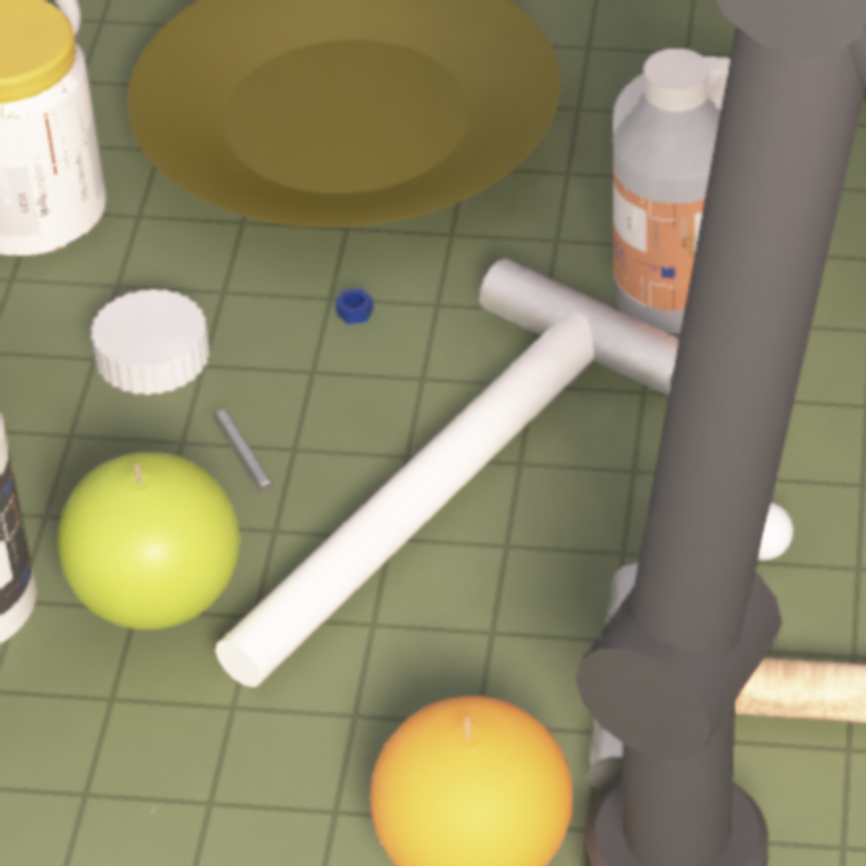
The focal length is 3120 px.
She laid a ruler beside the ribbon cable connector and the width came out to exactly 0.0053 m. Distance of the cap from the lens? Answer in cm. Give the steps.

True span ≈ 5.3 cm
Endpoints: (96, 350), (207, 332)
Span in the image = √((207 − 96)² + (350 − 332)²) = 112 px
Distance = focal length × true span ÷ span in the image = 3120 × 5.3 ÷ 112 = 147.6 cm
